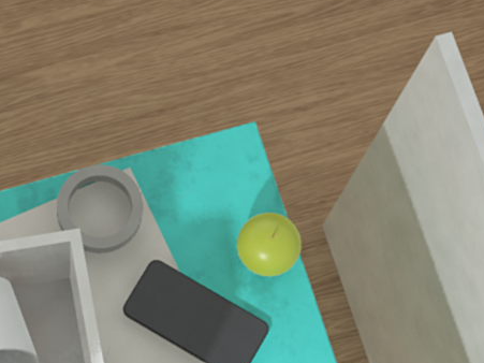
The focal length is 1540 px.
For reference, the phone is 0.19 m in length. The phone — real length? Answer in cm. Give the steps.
True size ≈ 19.0 cm (your figure)
So the length is 19.0 cm.
